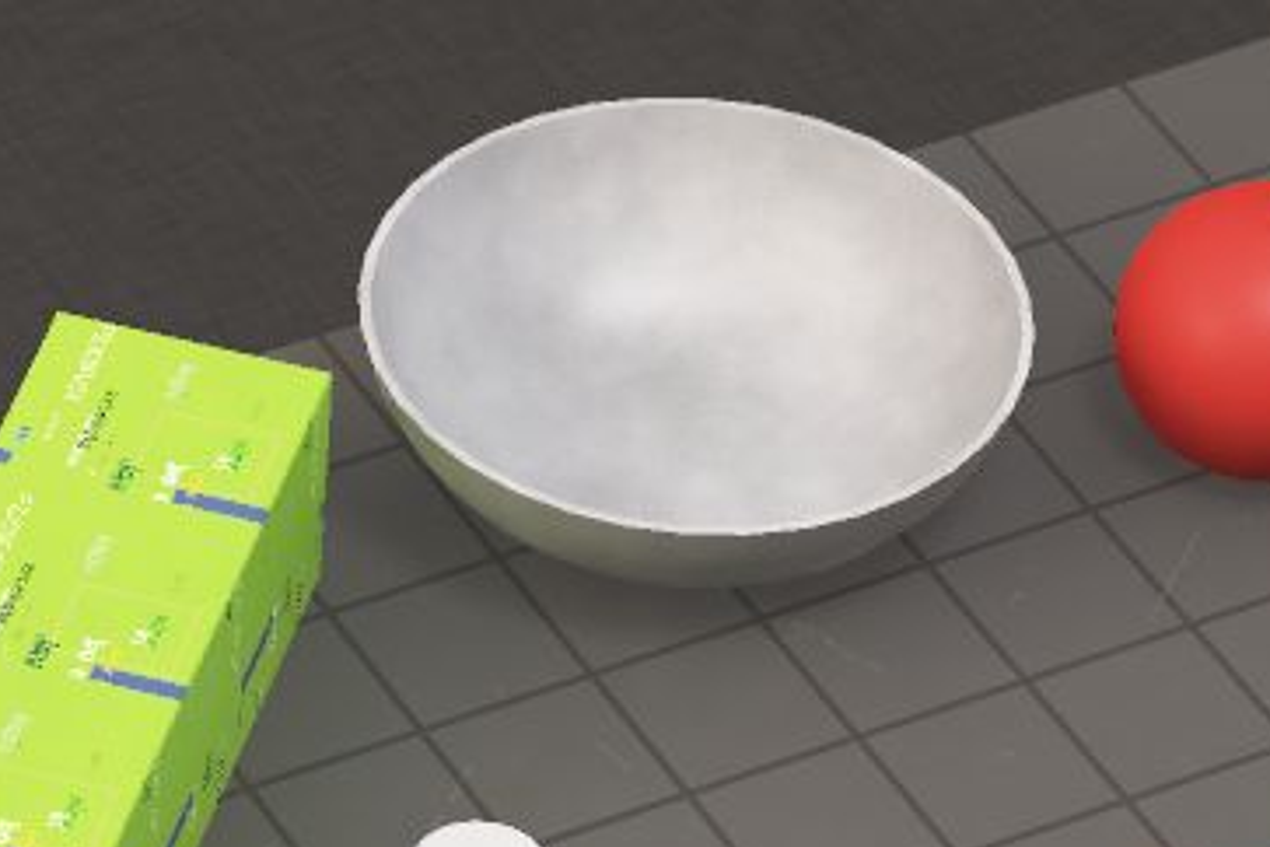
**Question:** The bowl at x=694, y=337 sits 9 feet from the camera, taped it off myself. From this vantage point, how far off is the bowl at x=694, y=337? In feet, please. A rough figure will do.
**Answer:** 9

